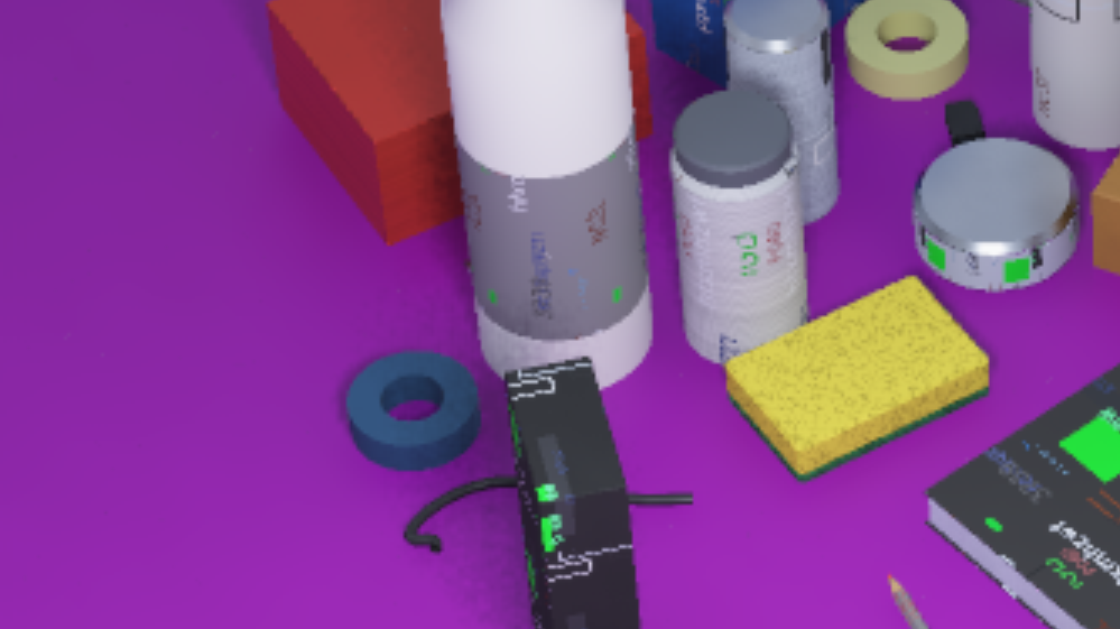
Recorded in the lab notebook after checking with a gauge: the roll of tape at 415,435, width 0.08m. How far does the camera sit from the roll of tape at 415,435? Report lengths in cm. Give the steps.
Physical size = 8.0 cm (your figure)
Edge pixels: (348, 410), (479, 410)
Size in pixels = 479 - 348 = 131 px
Focal length ≈ 6270 px
Distance = focal length · physical size / size in pixels = 6270 · 8.0 / 131 = 382.9 cm
